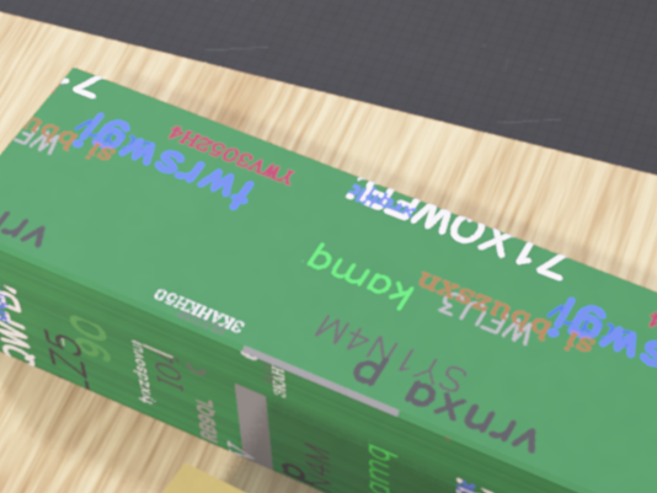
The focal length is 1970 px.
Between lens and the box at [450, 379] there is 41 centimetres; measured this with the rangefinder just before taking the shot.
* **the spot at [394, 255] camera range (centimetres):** 43.1
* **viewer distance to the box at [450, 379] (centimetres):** 41
